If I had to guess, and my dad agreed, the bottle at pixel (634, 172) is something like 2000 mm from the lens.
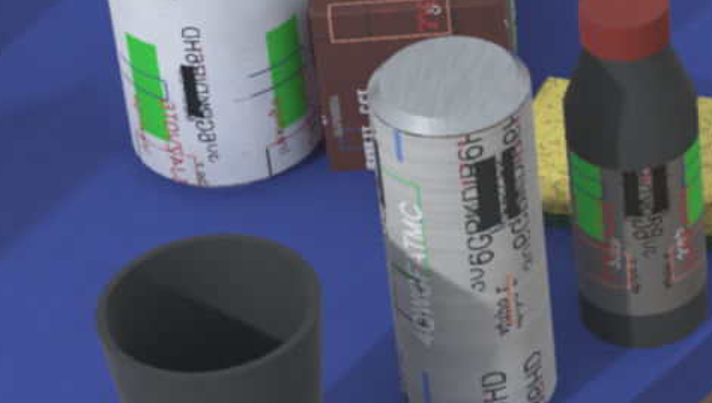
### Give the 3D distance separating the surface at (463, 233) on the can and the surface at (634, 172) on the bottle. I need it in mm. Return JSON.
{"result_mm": 73}

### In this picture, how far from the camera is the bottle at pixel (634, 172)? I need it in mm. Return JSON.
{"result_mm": 1213}

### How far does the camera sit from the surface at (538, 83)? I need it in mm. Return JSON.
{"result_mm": 1390}

